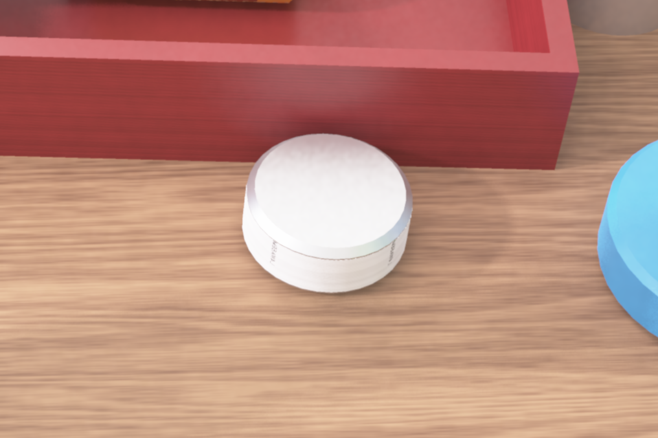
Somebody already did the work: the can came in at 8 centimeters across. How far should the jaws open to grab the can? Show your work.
Physical size: about 8.0 cm (as stated)
So the width is 8.0 cm.
